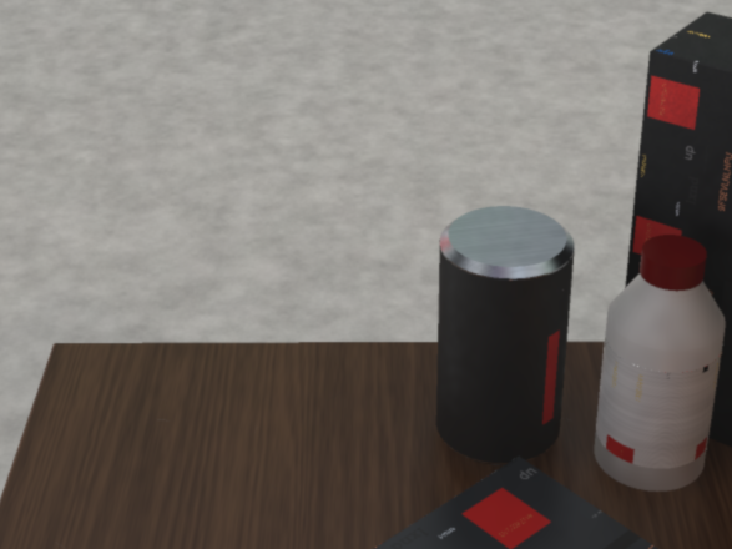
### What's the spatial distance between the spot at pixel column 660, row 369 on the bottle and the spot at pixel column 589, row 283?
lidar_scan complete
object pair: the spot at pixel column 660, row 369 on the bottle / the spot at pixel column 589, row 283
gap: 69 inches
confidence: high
69 inches

